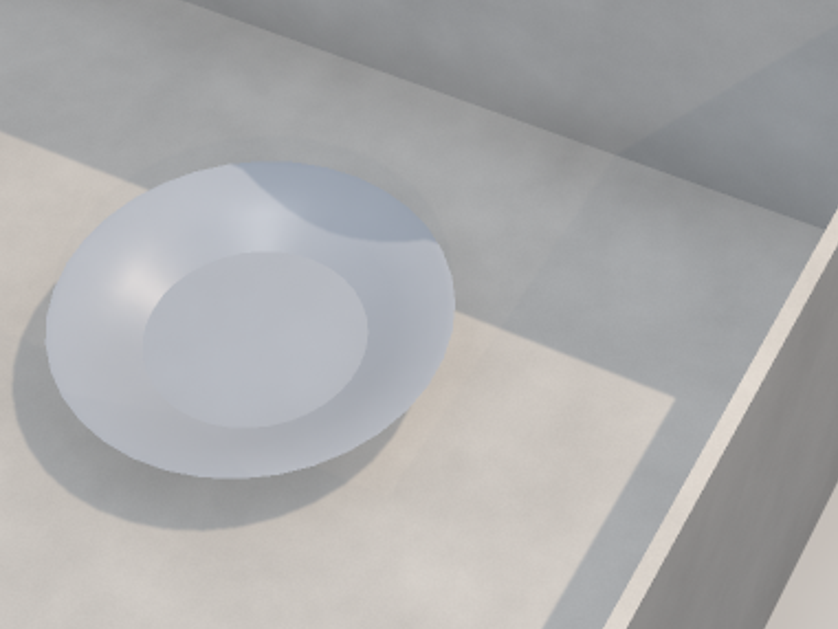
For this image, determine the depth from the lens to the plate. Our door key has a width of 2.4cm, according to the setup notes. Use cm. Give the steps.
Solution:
Real span ≈ 14.9 cm
Edge pixels: (48, 340), (455, 299)
Apparent span = √((455 - 48)² + (340 - 299)²) = 409 px
Focal length ≈ 2190 px
Distance from the camera = focal length · real span / apparent span = 2190 · 14.9 / 409 = 79.8 cm
